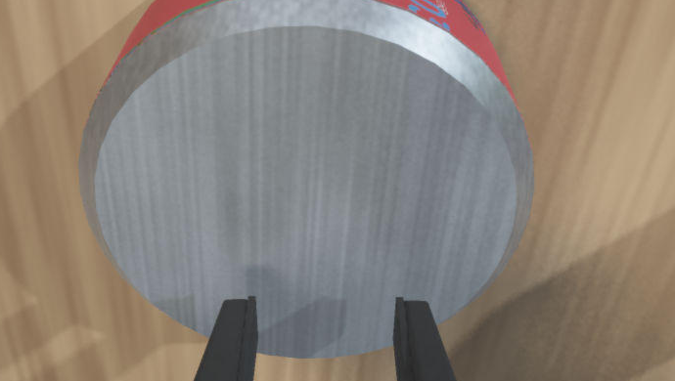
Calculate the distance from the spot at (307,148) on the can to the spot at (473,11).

~49 mm

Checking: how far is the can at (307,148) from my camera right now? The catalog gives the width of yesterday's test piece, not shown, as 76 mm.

~125 mm

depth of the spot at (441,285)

~144 mm

